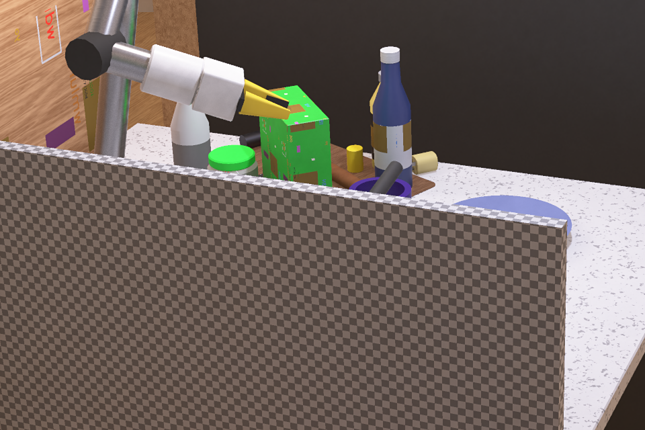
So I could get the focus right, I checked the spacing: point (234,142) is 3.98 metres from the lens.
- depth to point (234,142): 3.98 metres
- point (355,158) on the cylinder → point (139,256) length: 1.15 metres
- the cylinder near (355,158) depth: 3.77 metres
